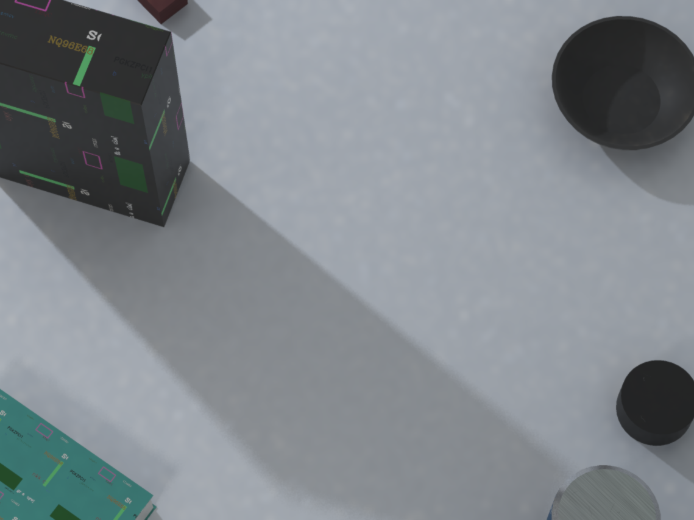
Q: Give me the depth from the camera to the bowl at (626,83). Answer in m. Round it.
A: 1.6 metres
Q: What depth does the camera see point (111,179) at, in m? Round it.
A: 1.5 metres
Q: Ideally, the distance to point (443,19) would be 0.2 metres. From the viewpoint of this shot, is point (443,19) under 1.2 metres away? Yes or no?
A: no
